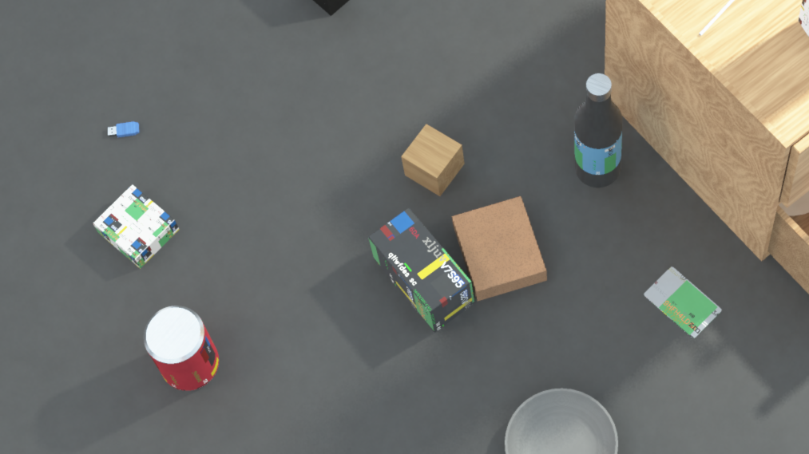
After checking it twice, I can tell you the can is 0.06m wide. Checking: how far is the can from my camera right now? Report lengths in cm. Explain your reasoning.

Physical span ≈ 6.0 cm (as stated)
Endpoints: (154, 362), (208, 334)
Span in the image = √((208 − 154)² + (362 − 334)²) = 61 px
Focal length ≈ 1850 px
Distance from the camera = focal length × physical span / span in the image = 1850 × 6.0 / 61 = 182.0 cm
